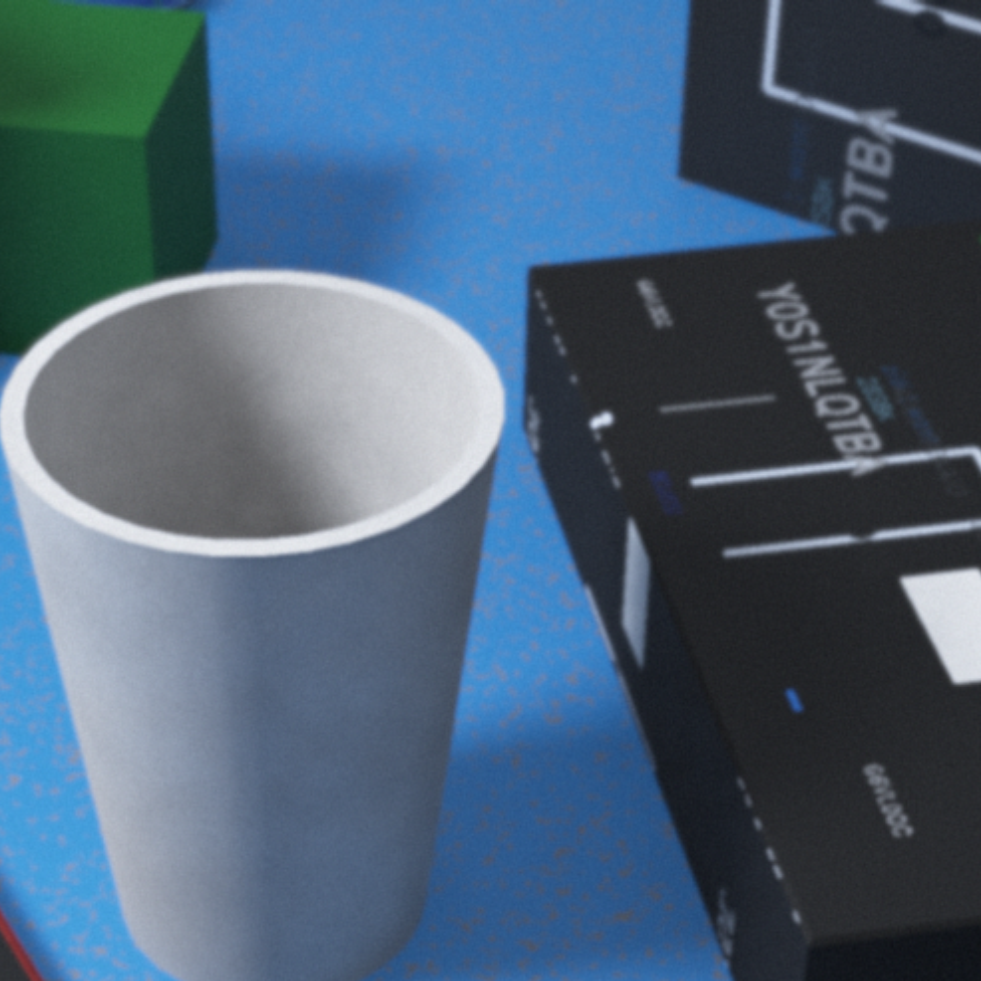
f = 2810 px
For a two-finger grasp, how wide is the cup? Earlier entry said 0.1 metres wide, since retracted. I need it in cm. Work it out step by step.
Depth ≈ 37.3 cm
Edge pixels: (64, 684), (476, 578)
Span in the image = sqrt((476 - 64)^2 + (684 - 578)^2) = 425 px
True span = depth * span in the image / focal length = 37.3 * 425 / 2810 = 5.6 cm
